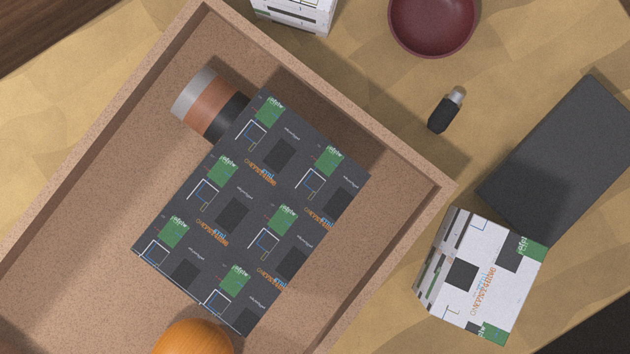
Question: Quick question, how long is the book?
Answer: approx. 18.8 cm

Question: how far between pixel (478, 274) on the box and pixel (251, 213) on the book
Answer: approx. 21.1 cm

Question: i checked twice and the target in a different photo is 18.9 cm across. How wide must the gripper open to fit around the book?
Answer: approx. 12.8 cm

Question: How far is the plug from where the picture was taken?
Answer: approx. 114.1 cm

